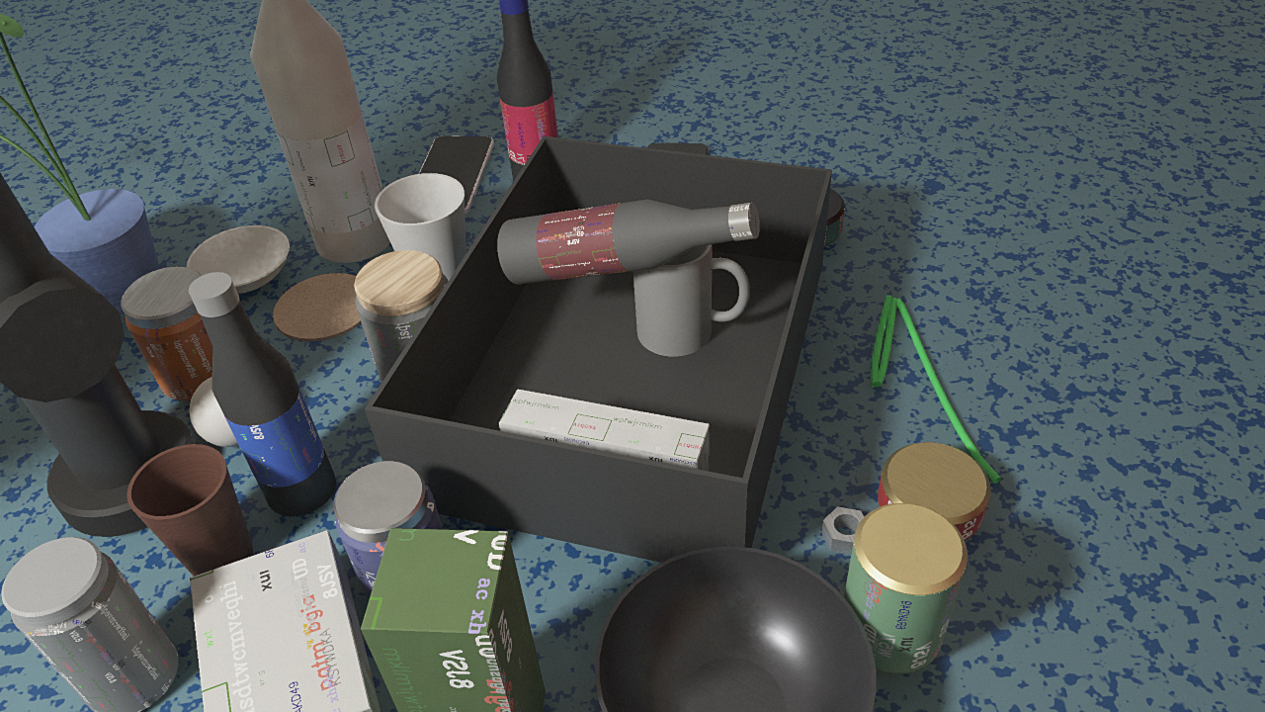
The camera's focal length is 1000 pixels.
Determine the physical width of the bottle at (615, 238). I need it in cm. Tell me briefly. The bottle at (615, 238): about 5.7 cm.
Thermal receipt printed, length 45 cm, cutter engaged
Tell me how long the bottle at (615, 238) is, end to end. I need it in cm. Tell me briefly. Around 23.6 cm, longest side.
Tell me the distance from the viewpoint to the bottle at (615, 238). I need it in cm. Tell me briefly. 84.8 cm, roughly.
